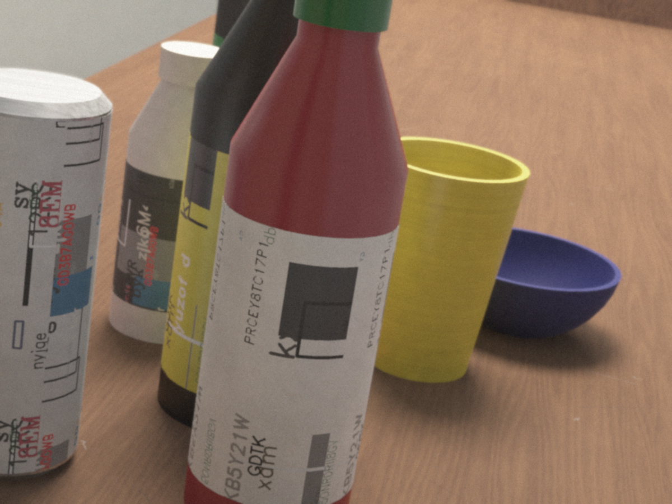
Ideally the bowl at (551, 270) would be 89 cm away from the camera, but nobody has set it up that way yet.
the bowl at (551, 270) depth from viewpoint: 71 cm
